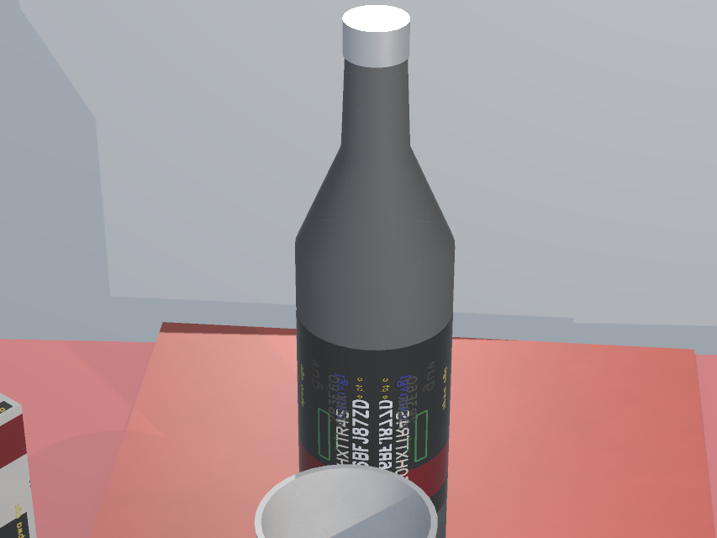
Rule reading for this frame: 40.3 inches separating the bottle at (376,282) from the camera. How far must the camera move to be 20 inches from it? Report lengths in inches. 20.3
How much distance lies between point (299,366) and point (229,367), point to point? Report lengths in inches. 10.6
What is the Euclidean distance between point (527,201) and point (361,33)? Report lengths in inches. 26.8
